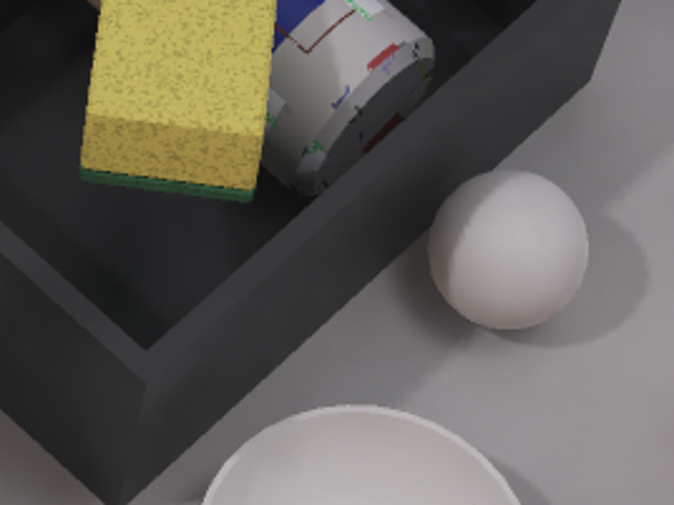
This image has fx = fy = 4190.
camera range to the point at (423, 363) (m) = 1.75
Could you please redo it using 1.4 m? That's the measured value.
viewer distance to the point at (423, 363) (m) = 1.4
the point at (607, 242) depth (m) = 1.43
